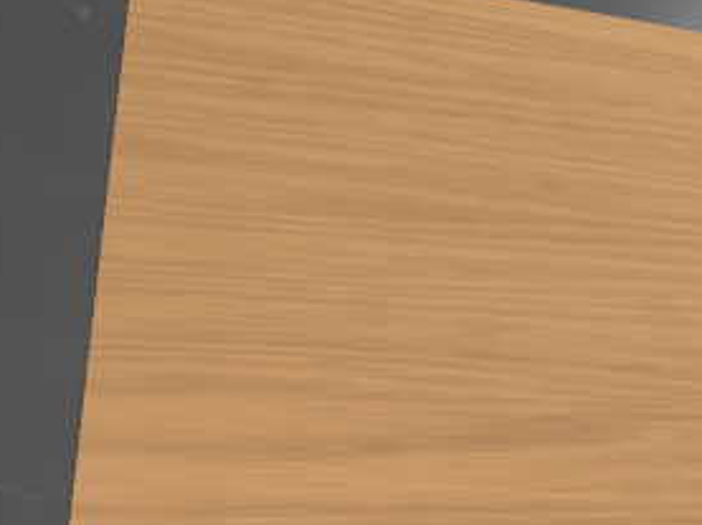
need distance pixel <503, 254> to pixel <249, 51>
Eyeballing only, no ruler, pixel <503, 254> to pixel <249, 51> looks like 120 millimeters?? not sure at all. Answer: 91 millimeters
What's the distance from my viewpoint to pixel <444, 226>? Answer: 248 millimeters
